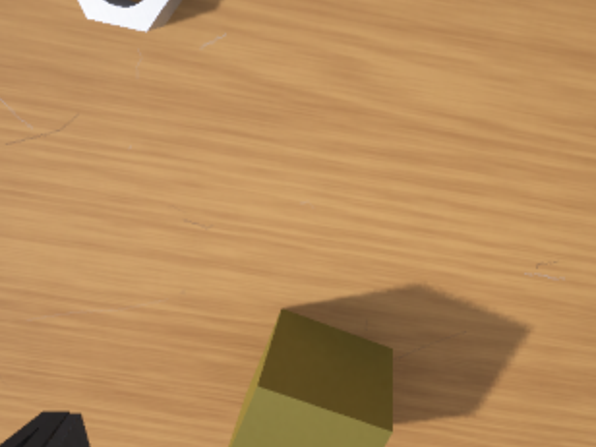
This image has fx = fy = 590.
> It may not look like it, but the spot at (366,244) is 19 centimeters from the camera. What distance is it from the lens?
19 centimeters
